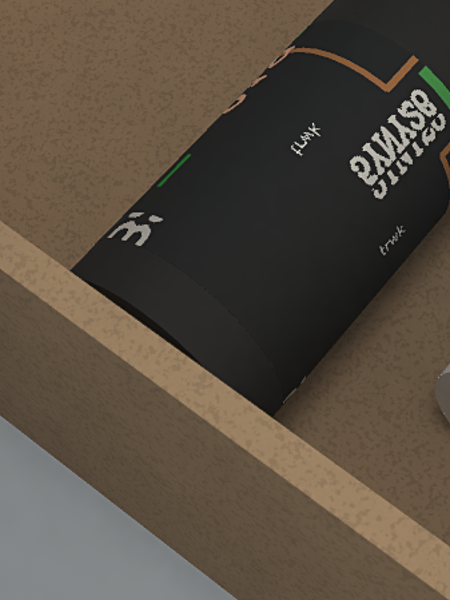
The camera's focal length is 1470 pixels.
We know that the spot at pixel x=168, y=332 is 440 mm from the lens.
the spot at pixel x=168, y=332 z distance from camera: 440 mm
